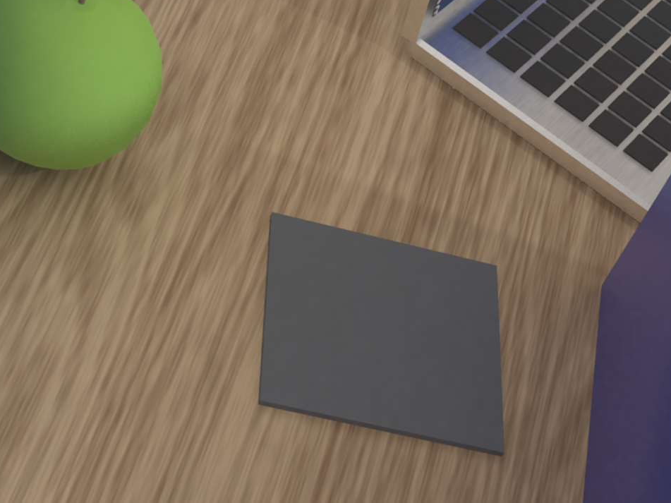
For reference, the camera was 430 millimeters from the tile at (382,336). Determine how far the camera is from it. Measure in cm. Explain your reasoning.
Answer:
Distance from the camera = 43.0 cm, as given
No estimate is needed, so the answer is 43.0 cm.
